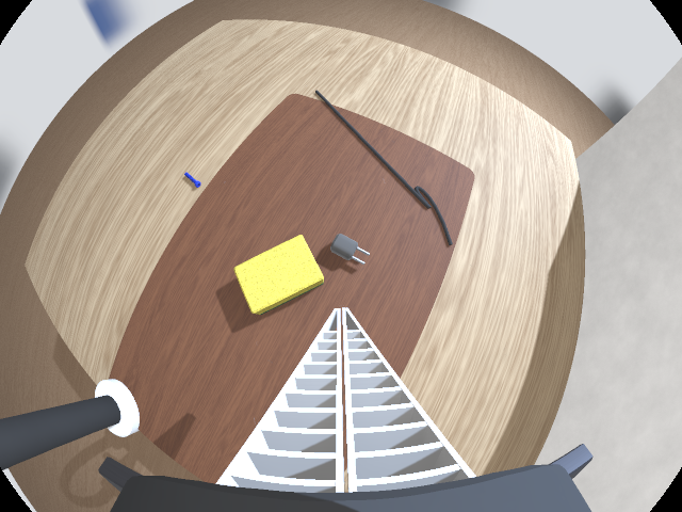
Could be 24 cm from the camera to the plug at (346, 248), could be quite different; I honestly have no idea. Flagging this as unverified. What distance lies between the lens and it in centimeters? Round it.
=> ~28 cm
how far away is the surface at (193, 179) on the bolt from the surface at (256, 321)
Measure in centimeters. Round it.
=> ~23 cm
